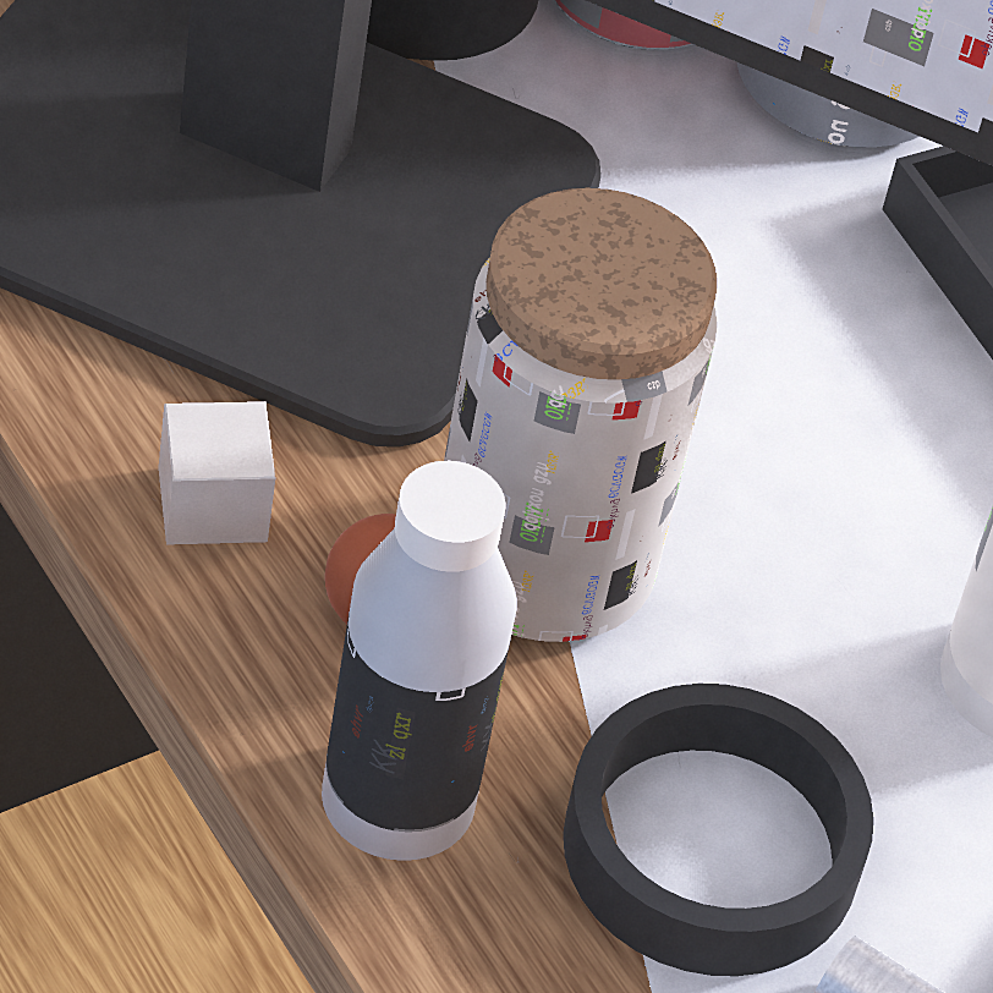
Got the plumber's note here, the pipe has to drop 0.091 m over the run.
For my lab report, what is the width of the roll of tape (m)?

0.091

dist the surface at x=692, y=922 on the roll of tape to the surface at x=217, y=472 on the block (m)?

0.214

